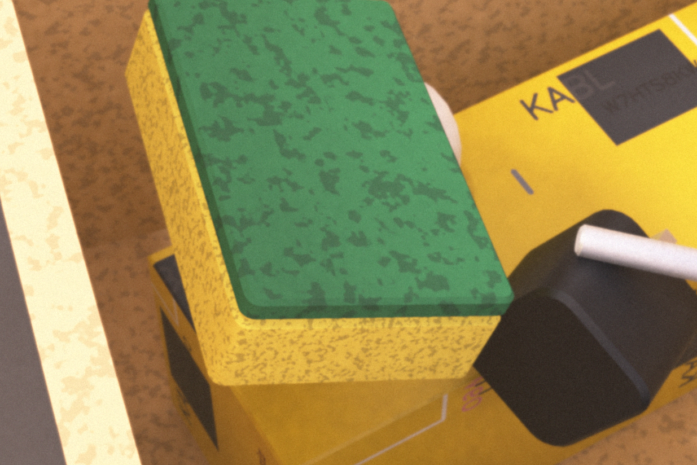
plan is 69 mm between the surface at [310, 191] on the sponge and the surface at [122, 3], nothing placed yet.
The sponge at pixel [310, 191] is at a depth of 339 mm.
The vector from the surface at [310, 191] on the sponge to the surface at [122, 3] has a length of 130 mm.
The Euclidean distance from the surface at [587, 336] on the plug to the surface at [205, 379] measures 110 mm.
